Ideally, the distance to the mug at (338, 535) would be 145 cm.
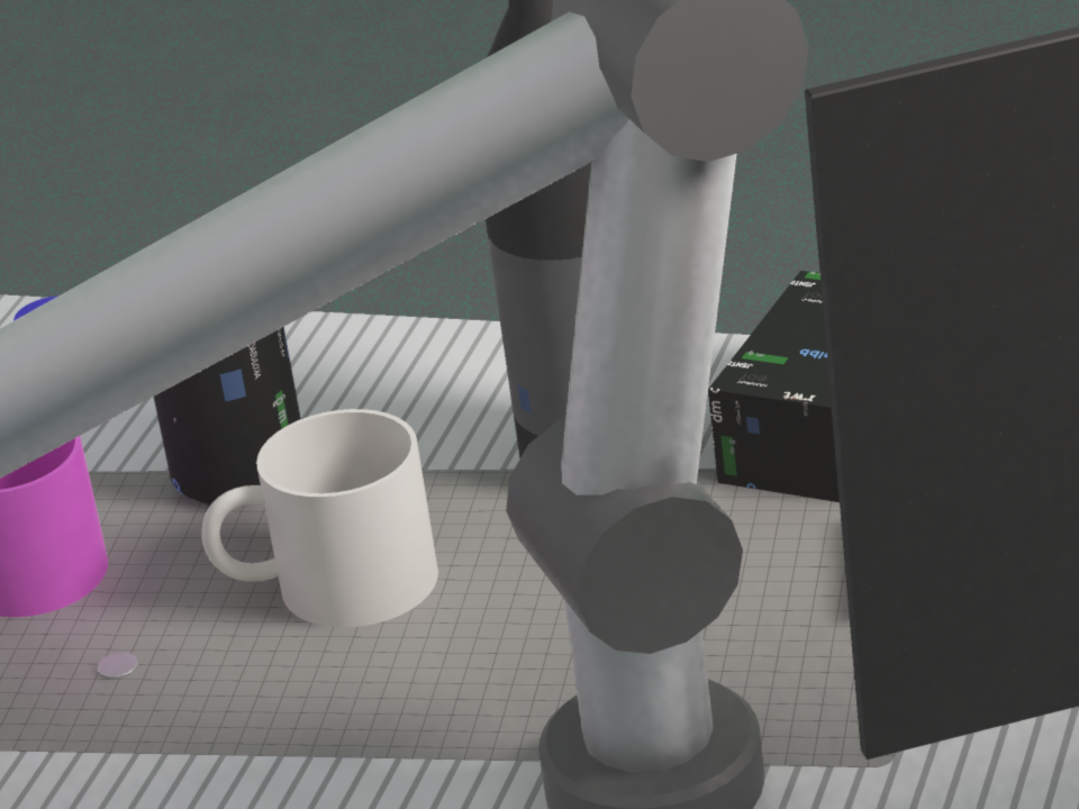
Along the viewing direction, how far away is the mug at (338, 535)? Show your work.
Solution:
Actual span ≈ 12.2 cm
Edges: (202, 542), (426, 505)
Span in pixels = sqrt((426 - 202)^2 + (542 - 505)^2) = 227 px
Focal length ≈ 3270 px
Distance = focal length * actual span / span in pixels = 3270 * 12.2 / 227 = 175.7 cm
